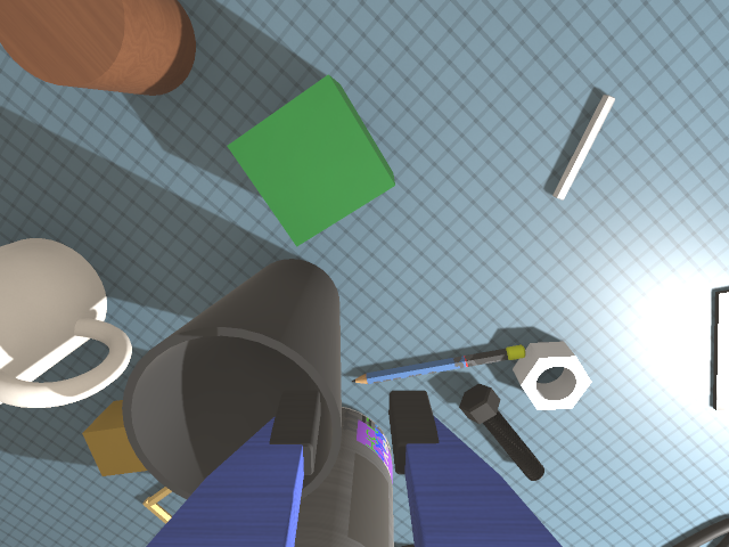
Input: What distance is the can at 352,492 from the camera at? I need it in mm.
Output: 209mm.
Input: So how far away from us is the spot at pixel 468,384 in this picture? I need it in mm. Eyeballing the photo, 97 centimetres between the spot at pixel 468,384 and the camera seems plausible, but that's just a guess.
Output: 262mm.
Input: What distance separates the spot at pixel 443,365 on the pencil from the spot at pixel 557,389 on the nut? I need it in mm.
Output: 65mm.
